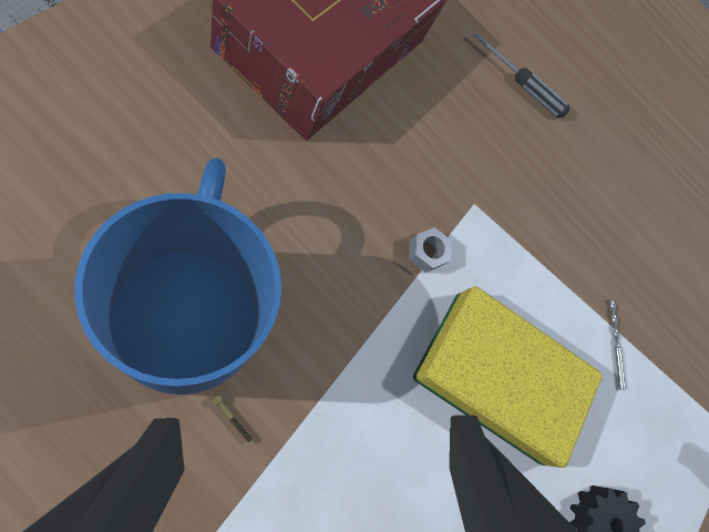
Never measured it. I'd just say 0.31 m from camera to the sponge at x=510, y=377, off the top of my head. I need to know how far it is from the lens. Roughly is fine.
~0.36 m
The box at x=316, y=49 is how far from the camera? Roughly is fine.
~0.35 m
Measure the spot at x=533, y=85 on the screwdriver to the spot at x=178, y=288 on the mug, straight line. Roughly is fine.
~0.31 m
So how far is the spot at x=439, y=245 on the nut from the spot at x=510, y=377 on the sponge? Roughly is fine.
~0.1 m
